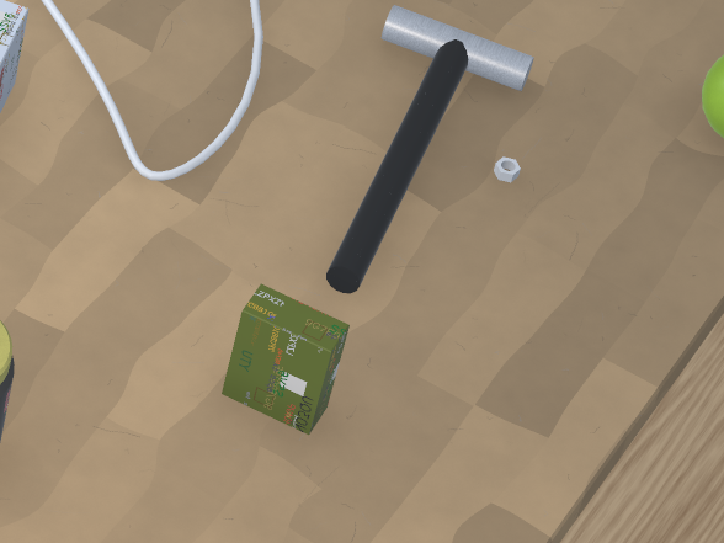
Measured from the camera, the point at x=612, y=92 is 339 centimetres away.
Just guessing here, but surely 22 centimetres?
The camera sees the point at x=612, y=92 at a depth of 339 centimetres.
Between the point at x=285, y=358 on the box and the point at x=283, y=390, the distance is 3 centimetres.
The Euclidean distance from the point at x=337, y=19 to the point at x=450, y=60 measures 10 centimetres.
